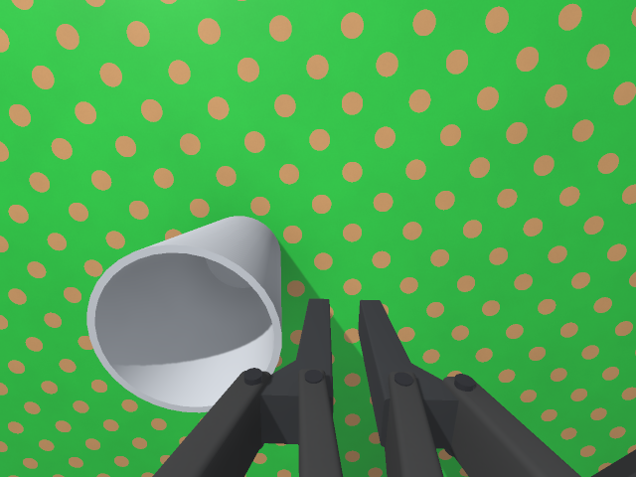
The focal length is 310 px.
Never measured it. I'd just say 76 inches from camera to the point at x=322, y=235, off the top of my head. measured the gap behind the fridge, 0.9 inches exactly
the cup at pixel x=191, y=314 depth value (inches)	6.9
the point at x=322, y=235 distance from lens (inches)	8.2
